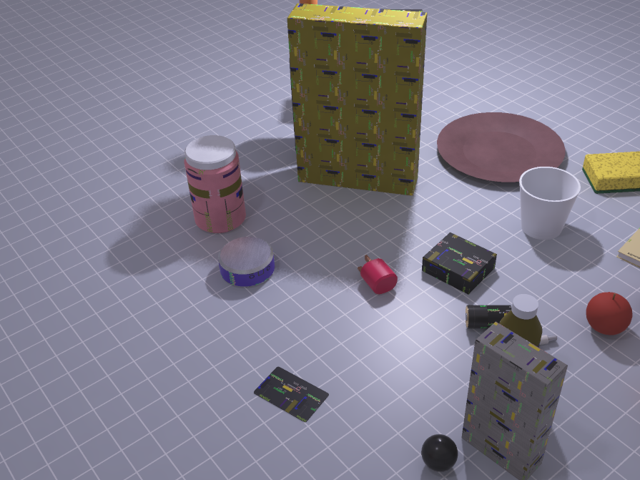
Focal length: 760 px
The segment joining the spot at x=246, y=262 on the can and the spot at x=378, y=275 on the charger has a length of 20 centimeters.
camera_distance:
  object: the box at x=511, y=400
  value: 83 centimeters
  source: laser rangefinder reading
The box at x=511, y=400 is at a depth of 83 centimeters.
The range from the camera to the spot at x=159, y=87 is 164 centimeters.
